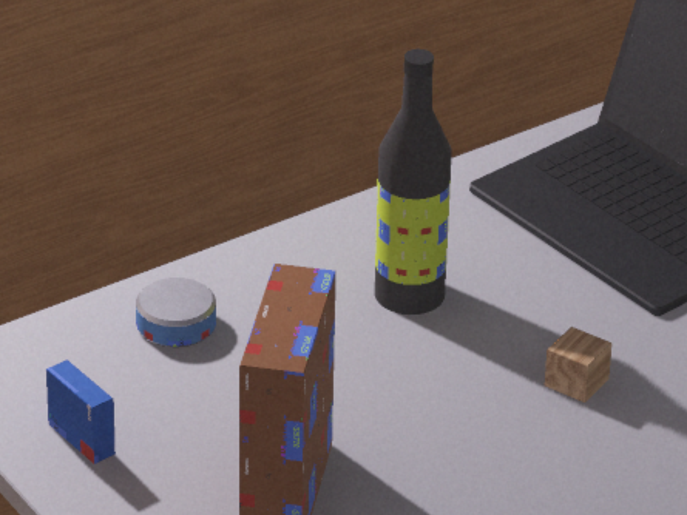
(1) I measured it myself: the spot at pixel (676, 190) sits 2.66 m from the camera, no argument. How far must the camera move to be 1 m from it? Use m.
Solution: 1.66 m
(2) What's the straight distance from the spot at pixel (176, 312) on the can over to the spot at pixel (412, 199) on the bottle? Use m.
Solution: 0.21 m
